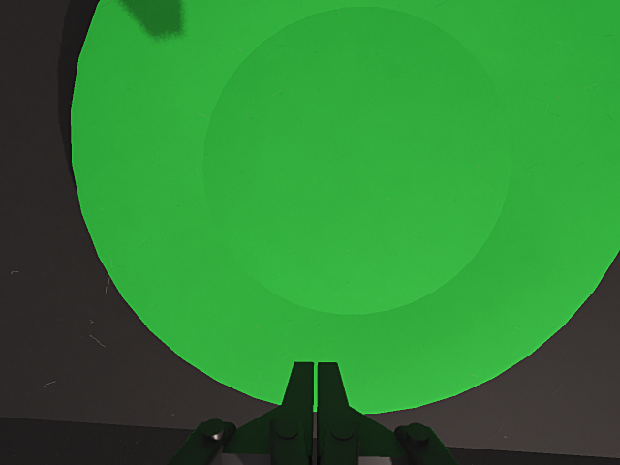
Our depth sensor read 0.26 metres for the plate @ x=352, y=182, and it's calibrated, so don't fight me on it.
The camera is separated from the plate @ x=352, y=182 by 0.26 metres.
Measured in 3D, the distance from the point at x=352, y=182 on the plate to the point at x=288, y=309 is 0.101 metres.
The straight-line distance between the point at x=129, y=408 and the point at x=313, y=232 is 0.211 metres.
